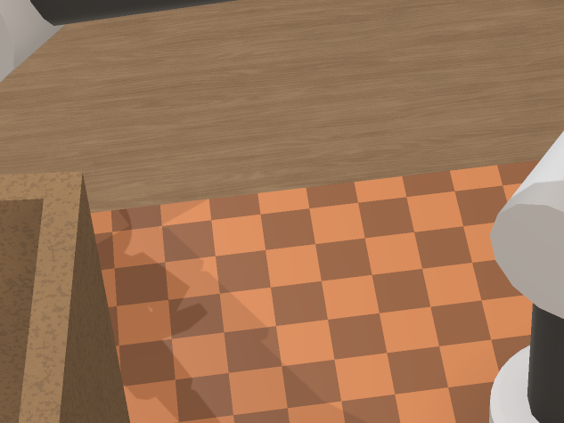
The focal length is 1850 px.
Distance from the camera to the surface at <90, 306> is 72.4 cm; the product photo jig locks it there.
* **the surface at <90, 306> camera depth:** 72.4 cm.
